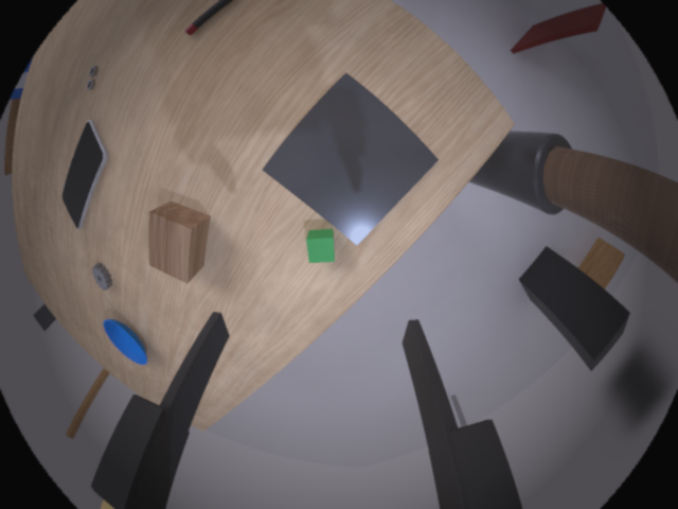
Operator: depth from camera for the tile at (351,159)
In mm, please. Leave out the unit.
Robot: 164
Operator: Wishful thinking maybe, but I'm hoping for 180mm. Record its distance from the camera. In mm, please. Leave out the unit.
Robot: 164
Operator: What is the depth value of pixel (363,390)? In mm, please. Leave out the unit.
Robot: 1844
